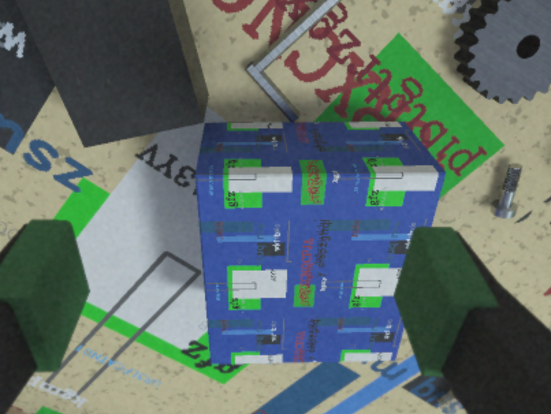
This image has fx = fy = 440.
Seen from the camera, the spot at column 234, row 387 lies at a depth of 29.7 cm.
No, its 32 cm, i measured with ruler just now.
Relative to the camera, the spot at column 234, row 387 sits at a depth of 32 cm.
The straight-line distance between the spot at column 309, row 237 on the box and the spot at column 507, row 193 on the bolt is 11.8 cm.
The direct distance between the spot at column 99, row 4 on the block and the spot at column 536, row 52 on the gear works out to 17.2 cm.
